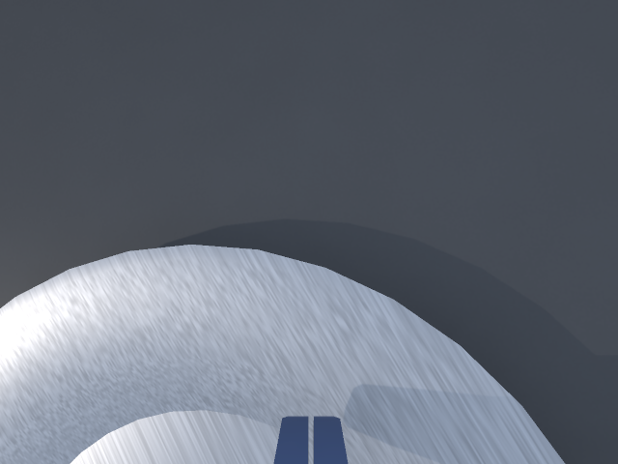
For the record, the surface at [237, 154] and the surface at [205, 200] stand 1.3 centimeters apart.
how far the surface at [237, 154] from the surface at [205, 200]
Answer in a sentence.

Taking depth into account, the surface at [237, 154] and the surface at [205, 200] are 1.3 centimeters apart.

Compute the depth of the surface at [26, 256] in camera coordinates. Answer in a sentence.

The surface at [26, 256] is at a depth of 11.6 centimeters.

